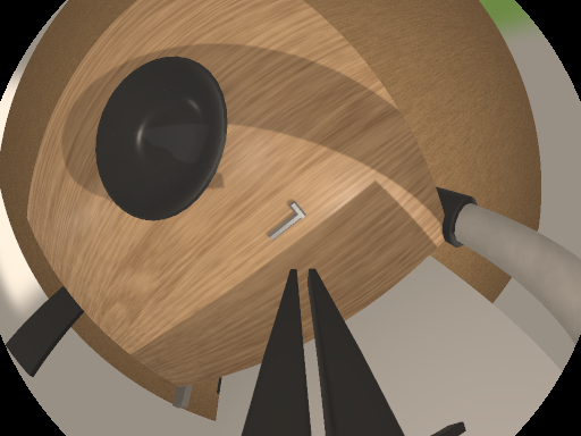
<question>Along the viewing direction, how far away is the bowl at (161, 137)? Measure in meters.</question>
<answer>about 0.176 metres</answer>
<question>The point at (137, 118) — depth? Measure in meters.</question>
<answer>about 0.158 metres</answer>
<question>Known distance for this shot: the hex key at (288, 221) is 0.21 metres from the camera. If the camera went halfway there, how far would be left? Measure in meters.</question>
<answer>0.105 metres</answer>
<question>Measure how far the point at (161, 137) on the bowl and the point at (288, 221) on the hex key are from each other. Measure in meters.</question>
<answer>about 0.175 metres</answer>
